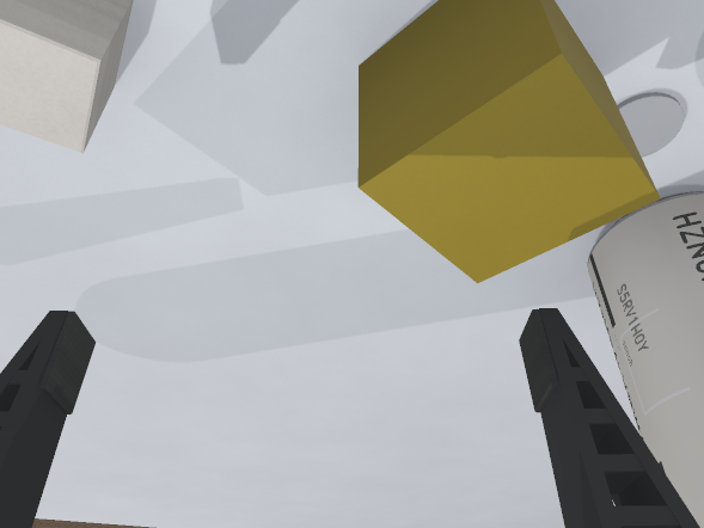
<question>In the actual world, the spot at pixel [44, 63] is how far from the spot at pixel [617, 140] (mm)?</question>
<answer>around 107 millimetres</answer>
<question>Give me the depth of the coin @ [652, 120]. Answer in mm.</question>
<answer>around 143 millimetres</answer>
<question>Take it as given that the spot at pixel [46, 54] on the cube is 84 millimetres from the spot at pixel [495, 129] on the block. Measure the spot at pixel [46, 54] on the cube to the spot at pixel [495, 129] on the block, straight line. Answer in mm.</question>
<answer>84 millimetres</answer>
